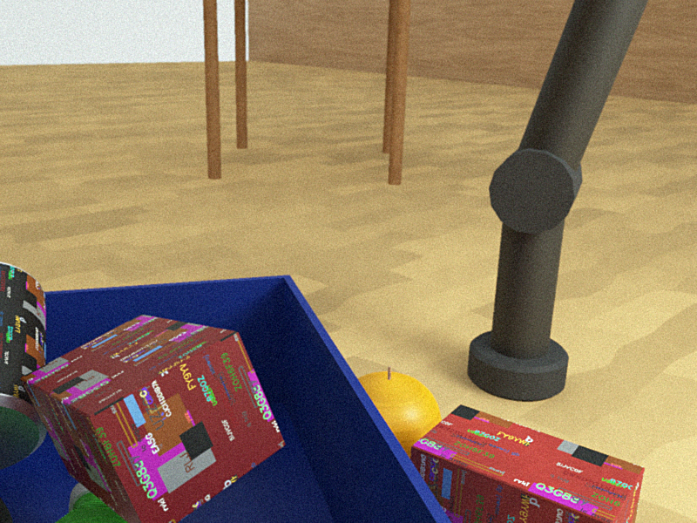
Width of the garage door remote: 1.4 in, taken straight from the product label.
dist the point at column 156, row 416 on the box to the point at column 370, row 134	76.3 in
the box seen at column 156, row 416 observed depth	12.6 in
